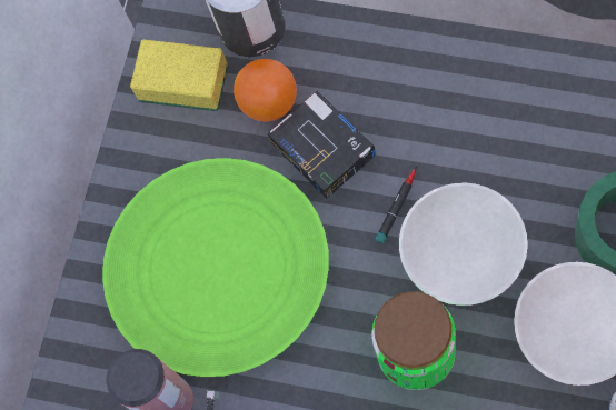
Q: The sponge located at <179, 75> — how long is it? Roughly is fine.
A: It measures roughly 10 cm.
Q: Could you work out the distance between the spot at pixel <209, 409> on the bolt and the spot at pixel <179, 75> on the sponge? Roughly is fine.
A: ~36 cm
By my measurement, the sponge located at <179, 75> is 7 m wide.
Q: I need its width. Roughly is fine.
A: 7 m can't be right. It looks like about 7 cm.
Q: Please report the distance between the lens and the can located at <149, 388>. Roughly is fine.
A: Around 105 cm.
